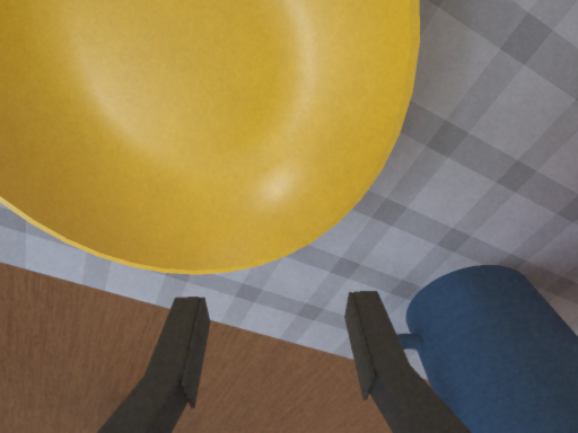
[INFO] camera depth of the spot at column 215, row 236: 16.4 centimetres
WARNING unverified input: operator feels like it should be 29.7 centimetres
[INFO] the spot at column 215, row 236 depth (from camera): 16.4 centimetres
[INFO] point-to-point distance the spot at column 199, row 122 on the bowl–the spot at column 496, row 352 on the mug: 19.1 centimetres
